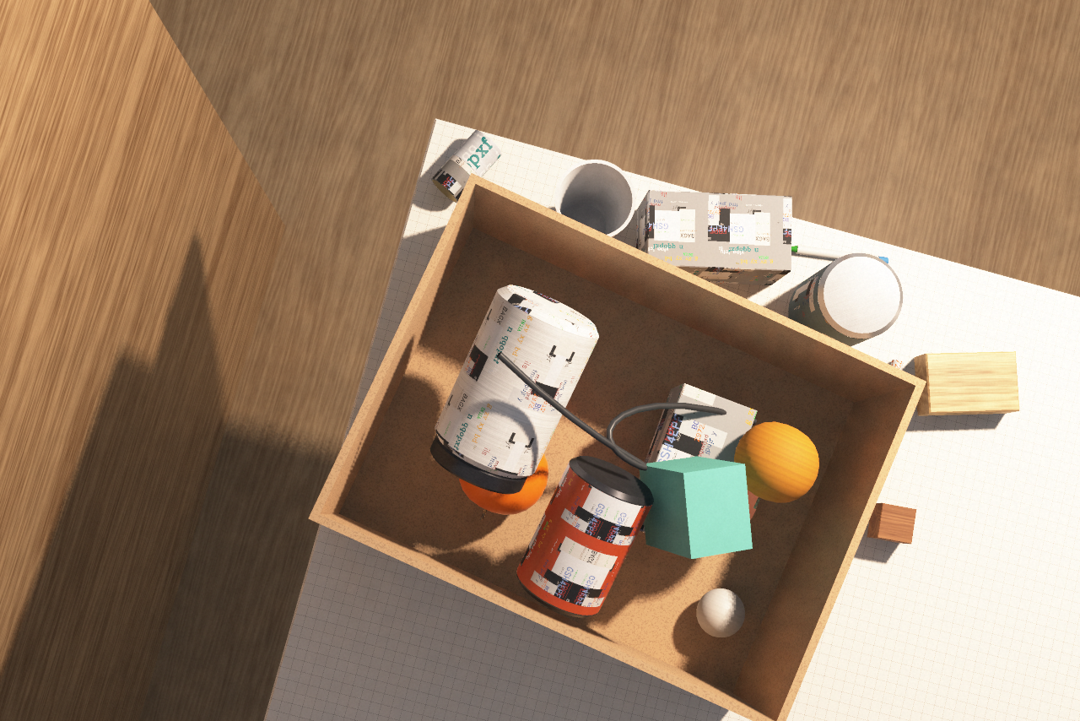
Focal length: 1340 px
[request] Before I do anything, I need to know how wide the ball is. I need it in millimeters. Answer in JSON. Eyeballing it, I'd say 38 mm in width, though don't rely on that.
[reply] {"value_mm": 42}
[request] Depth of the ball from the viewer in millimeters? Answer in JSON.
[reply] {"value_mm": 1165}
